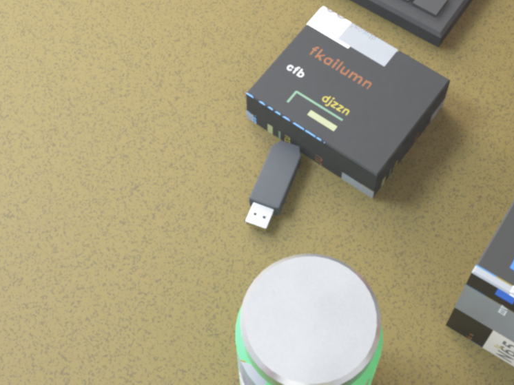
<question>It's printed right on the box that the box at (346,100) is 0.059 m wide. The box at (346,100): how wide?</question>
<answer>Width-wise, the box at (346,100) comes in at 0.059 m.</answer>
